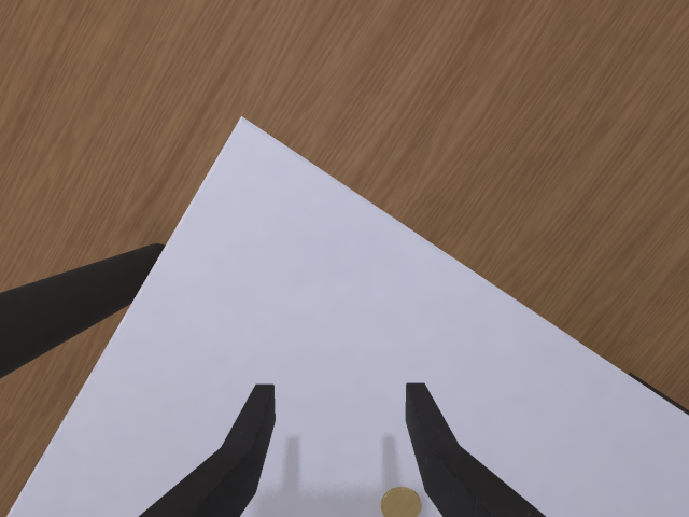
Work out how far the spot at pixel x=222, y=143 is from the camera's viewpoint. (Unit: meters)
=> Maybe 0.84 metres.
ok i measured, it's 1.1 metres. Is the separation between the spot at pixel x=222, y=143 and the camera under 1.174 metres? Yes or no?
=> yes
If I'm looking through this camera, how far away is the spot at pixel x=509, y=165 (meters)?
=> 1.119 metres from the camera.
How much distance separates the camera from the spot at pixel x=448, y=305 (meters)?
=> 0.282 metres.
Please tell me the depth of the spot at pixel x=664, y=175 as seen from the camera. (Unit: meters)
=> That's 1.128 metres.
